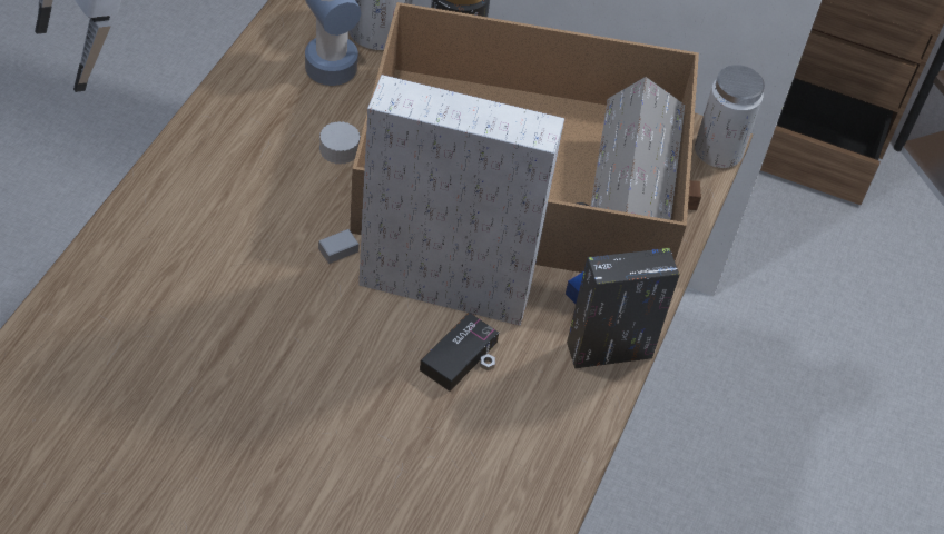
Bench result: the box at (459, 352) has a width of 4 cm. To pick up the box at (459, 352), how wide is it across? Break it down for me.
Real size = 4.0 cm, as given
Answer: 4.0 cm
